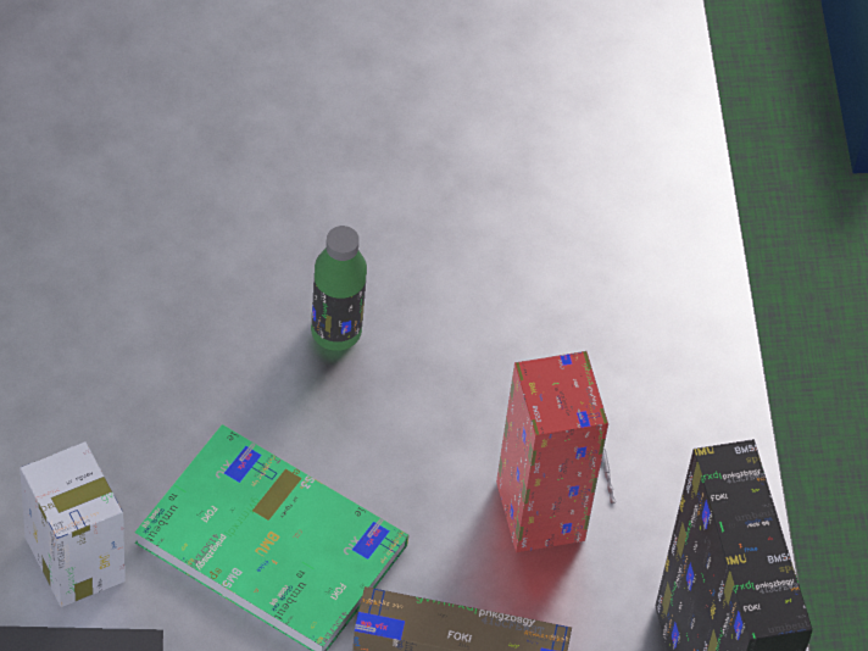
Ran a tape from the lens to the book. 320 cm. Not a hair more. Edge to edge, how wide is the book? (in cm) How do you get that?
Depth = 320.0 cm (as stated)
Edges: (176, 480), (361, 593)
Apparent size = sqrt((361 - 176)**2 + (593 - 480)**2) = 217 px
Focal length ~ 3570 px
Physical size = depth * apparent size / focal length = 320.0 * 217 / 3570 = 19.5 cm
